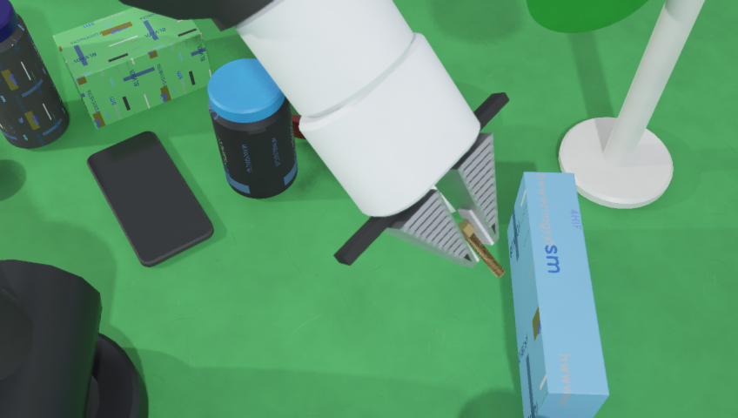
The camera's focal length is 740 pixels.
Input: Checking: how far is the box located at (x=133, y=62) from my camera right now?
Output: 70.6 centimetres
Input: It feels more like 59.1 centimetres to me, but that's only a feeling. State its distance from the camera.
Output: 70.6 centimetres
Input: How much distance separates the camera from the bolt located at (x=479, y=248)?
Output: 40.1 centimetres
